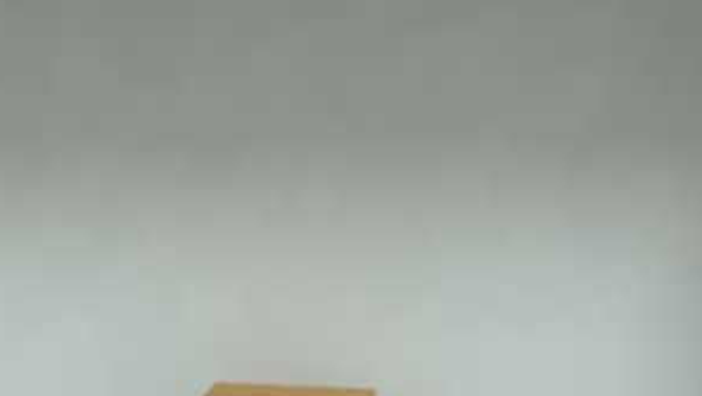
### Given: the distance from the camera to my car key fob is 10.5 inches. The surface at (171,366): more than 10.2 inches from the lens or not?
no

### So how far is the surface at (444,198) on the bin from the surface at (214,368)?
About 2.1 inches.

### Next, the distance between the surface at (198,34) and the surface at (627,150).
I'd say 2.9 inches.

